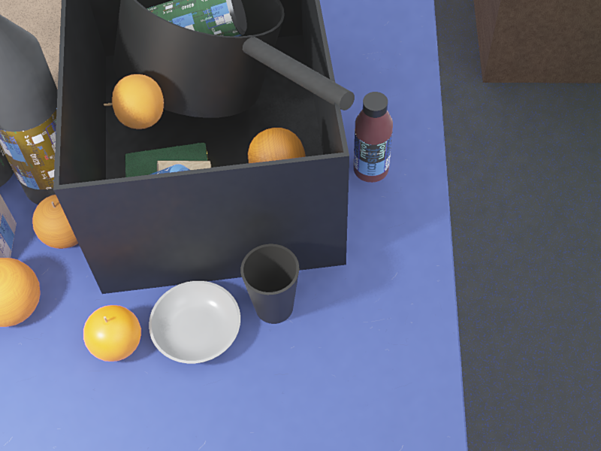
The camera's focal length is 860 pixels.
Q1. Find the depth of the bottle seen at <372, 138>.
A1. 1055 mm.

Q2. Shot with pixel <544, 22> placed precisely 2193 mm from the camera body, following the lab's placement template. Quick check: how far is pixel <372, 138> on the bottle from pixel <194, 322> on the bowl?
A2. 308 mm.

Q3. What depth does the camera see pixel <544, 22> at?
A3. 2193 mm.

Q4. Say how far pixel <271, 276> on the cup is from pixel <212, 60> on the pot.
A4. 263 mm.

